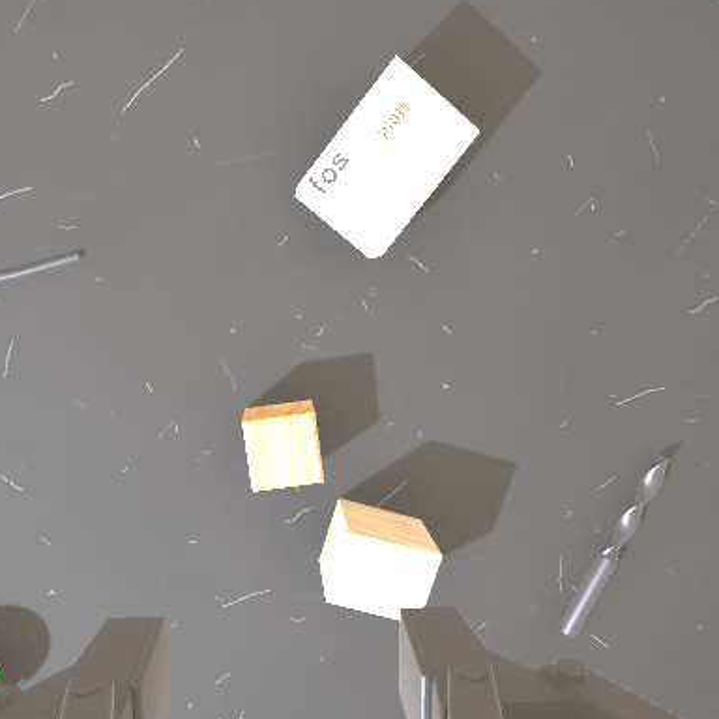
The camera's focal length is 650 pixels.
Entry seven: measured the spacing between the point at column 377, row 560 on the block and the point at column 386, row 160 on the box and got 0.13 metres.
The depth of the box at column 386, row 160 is 0.21 metres.
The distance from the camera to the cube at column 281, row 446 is 0.22 metres.
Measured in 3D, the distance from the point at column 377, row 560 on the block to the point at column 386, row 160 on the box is 0.13 metres.
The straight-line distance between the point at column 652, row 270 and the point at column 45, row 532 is 0.25 metres.
